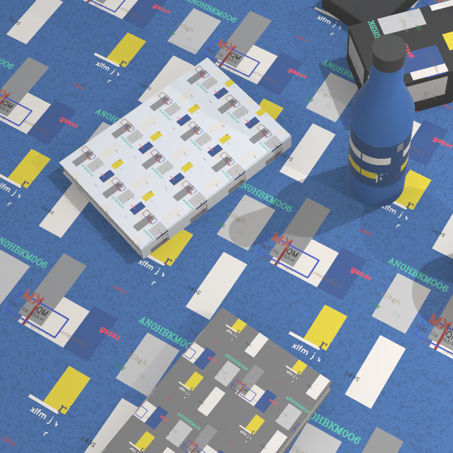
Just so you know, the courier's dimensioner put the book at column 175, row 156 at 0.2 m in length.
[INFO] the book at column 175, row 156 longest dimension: 0.2 m
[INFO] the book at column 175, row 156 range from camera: 1.2 m
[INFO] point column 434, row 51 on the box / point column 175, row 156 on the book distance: 0.29 m
